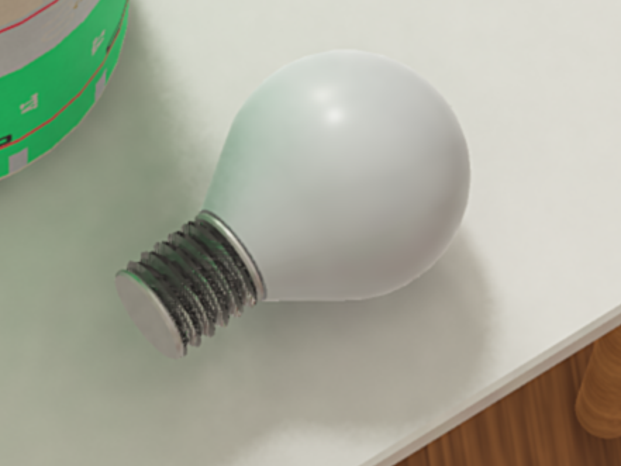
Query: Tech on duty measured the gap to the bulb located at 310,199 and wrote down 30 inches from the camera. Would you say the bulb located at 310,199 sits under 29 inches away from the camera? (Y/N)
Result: N.
